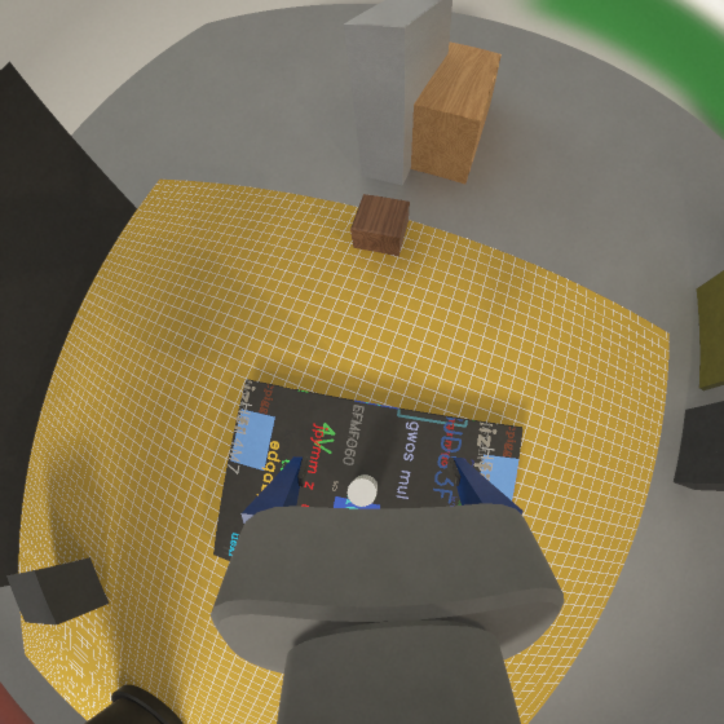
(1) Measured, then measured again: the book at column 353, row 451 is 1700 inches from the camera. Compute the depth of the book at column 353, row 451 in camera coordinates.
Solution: That 1700 inches doesn't fit this picture. I'd estimate 7.8 inches.
